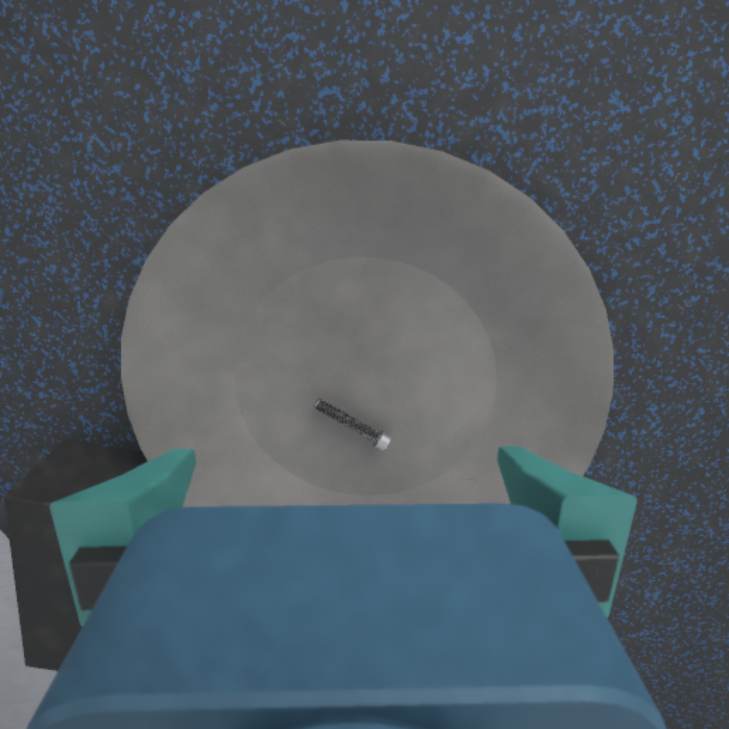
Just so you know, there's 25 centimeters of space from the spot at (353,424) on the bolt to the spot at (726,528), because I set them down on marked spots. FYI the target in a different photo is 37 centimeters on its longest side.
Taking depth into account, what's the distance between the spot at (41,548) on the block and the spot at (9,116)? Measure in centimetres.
23
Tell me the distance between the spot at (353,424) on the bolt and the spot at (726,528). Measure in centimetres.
25
